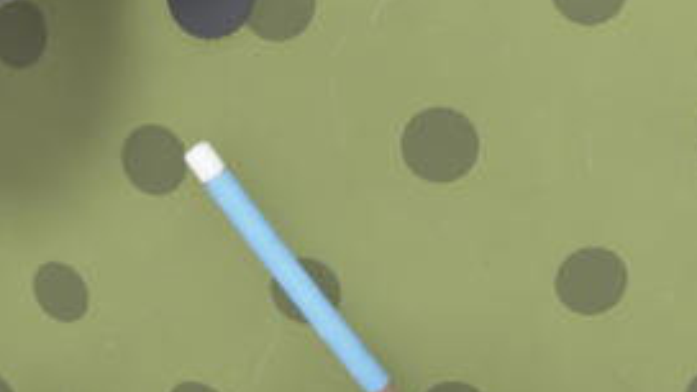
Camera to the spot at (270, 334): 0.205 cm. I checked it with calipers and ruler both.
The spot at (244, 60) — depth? 0.185 m
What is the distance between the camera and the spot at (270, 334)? 0.205 cm can't be right. It looks like about 0.205 m.
